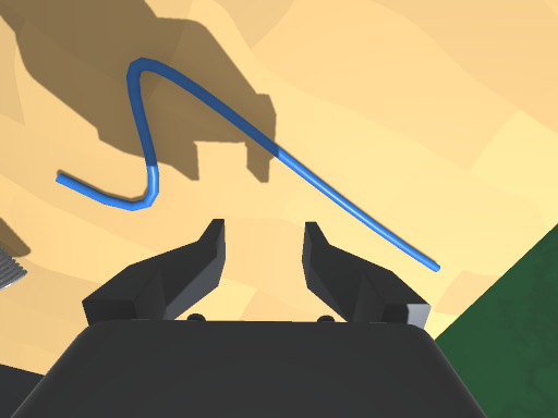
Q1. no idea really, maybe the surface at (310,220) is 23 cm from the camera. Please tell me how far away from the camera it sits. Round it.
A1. ~20 cm

